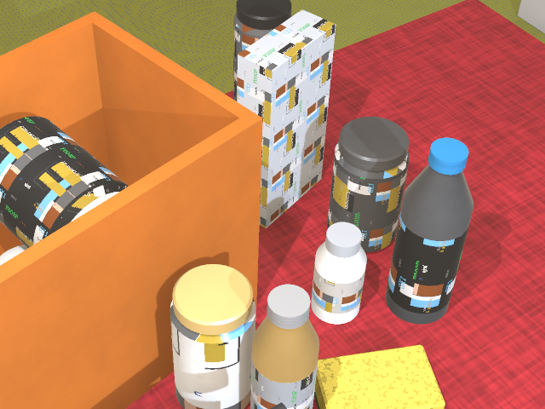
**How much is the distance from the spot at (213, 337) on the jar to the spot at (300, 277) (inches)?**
about 8.1 inches

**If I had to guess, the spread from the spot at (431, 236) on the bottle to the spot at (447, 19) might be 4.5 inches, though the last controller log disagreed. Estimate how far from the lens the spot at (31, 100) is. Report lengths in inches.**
about 30.5 inches

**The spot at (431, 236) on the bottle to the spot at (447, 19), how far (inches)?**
about 20.6 inches

